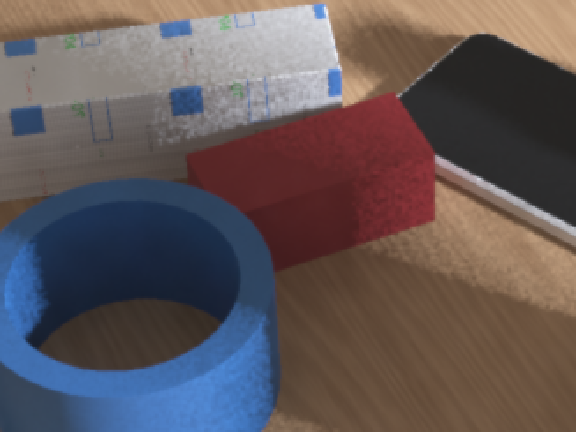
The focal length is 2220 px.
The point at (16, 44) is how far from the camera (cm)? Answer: Roughly 81 centimeters.
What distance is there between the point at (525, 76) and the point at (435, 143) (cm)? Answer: approx 5 centimeters
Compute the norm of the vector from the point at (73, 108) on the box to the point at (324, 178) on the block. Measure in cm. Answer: Looks like 9.4 centimeters.
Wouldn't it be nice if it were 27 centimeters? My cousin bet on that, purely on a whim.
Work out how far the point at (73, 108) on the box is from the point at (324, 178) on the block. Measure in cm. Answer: I'd say 9.4 centimeters.
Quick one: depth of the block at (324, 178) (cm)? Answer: Roughly 76.8 centimeters from the viewpoint.
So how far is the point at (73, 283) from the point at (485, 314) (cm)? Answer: About 14.2 centimeters apart.
